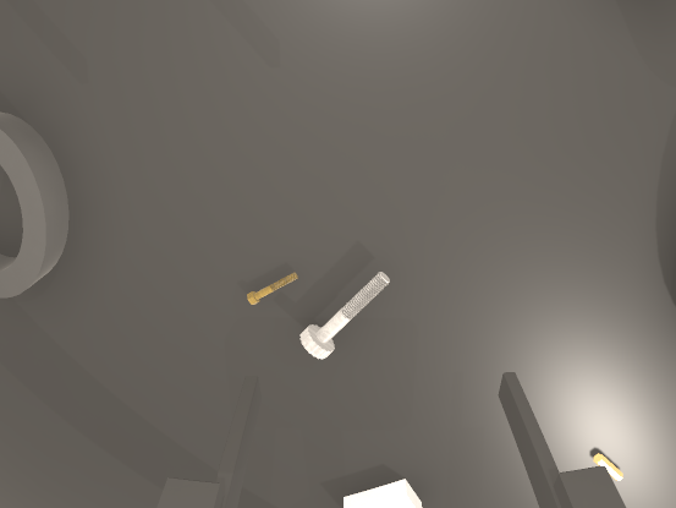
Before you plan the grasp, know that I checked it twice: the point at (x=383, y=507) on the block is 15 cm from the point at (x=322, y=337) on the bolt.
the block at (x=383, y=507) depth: 30 cm
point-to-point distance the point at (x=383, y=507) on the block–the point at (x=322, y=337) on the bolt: 15 cm
